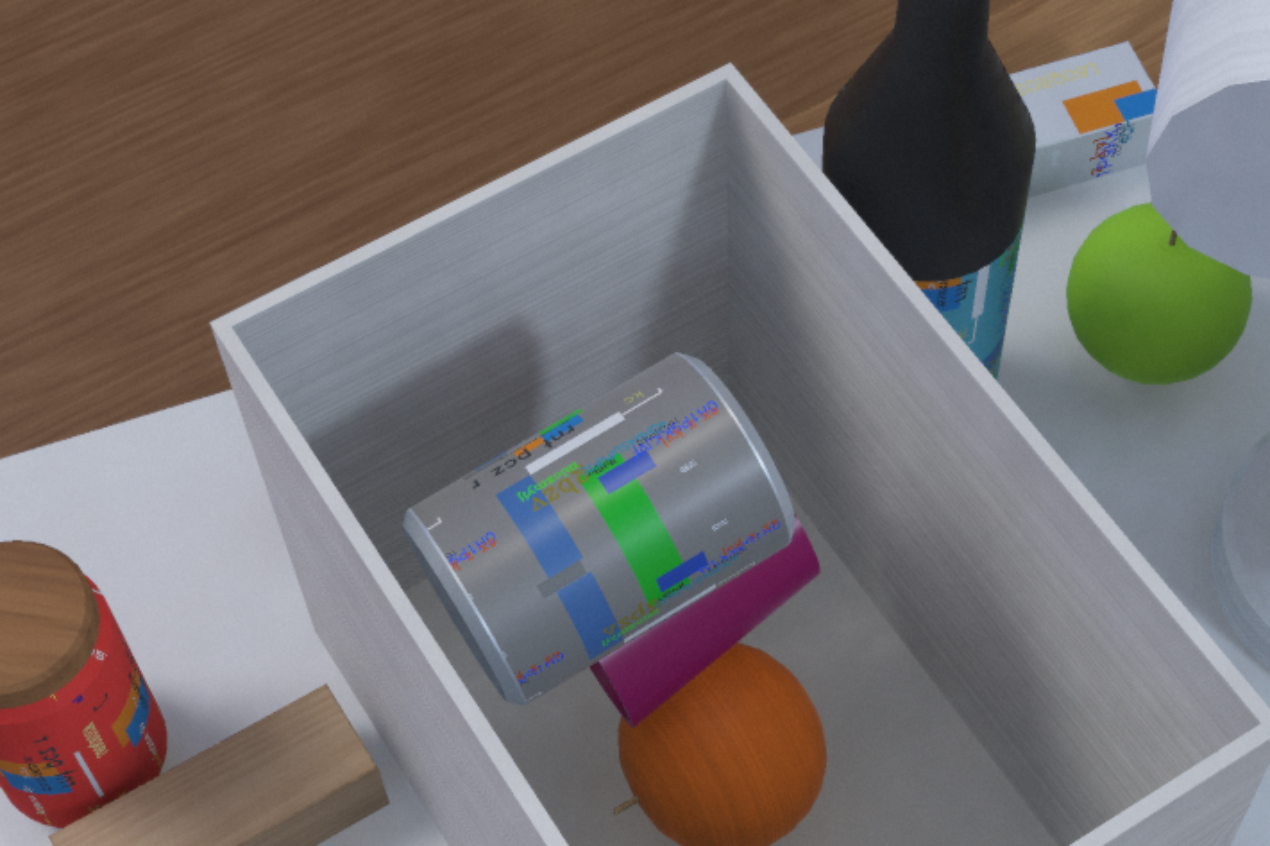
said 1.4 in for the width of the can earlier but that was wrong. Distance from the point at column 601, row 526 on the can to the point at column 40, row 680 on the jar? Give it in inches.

8.5 in

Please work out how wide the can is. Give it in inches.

2.8 in

